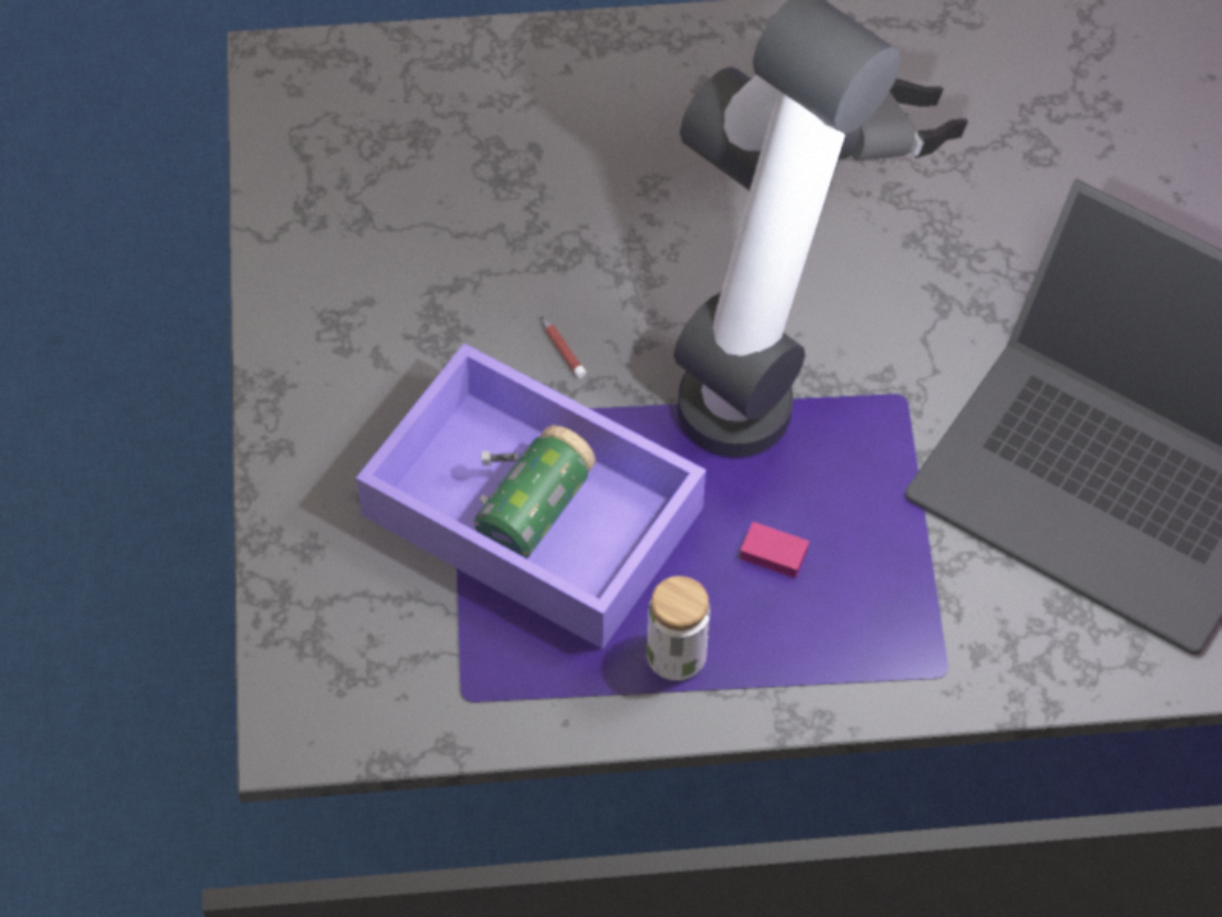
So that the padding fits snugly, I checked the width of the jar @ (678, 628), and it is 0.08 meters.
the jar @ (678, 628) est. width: 0.08 meters
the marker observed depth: 3.78 meters
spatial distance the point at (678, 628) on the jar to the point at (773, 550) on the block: 0.27 meters
